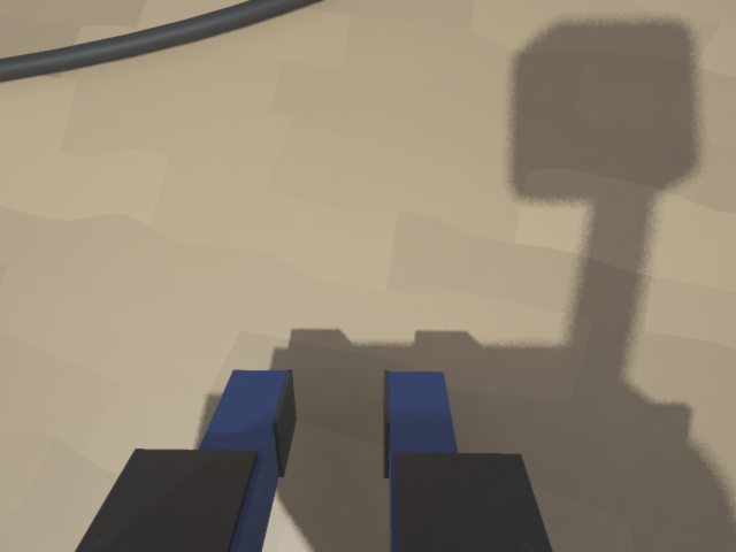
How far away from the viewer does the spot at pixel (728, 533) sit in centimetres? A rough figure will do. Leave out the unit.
13
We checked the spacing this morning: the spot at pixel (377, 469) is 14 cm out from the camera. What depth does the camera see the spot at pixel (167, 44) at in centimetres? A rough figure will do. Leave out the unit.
17
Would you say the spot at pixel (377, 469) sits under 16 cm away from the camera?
Yes
